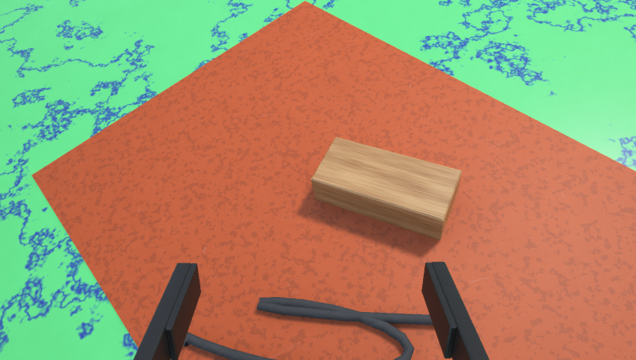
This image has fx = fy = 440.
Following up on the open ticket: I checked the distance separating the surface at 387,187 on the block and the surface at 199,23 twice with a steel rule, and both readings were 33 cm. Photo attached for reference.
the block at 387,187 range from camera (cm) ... 30.6
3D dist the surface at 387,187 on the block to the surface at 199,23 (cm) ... 33
